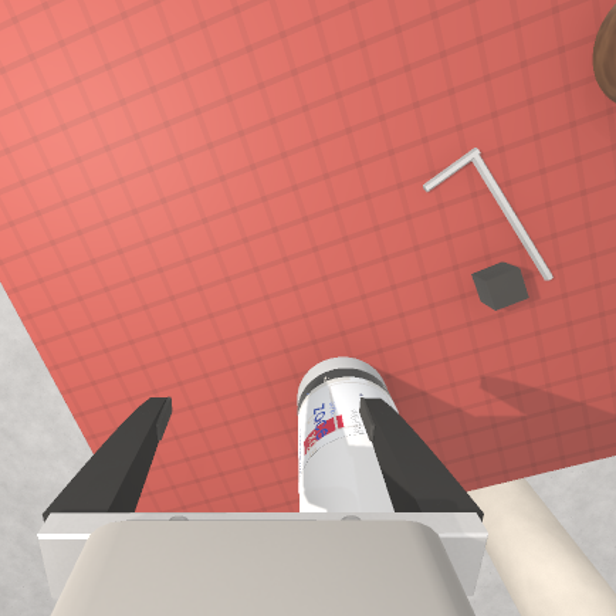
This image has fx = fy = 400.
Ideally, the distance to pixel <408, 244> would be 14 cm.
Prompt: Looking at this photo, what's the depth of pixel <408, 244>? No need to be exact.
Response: 22 cm.

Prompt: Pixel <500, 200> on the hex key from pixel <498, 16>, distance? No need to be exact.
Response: 8 cm.

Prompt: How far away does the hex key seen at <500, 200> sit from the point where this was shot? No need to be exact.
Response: 21 cm.

